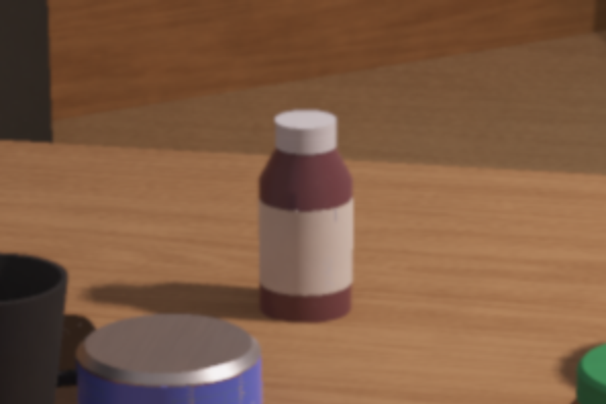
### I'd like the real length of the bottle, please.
Approximately 0.1m.

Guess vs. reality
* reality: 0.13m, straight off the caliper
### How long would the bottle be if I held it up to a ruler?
0.13m.

